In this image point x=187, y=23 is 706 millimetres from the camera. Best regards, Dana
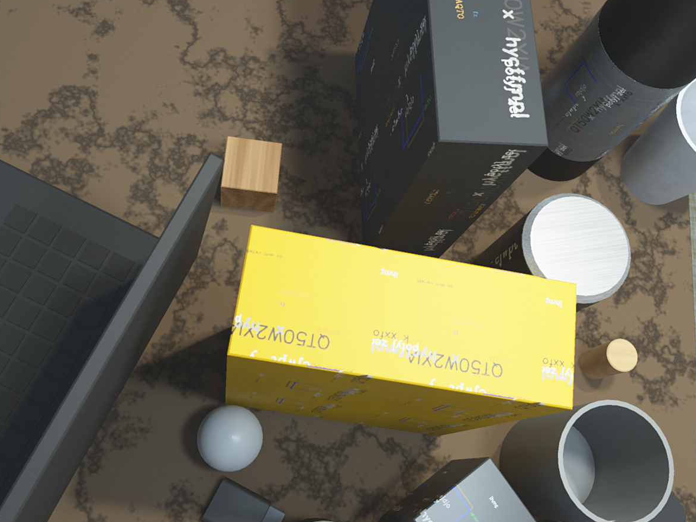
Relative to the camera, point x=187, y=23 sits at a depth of 706 millimetres.
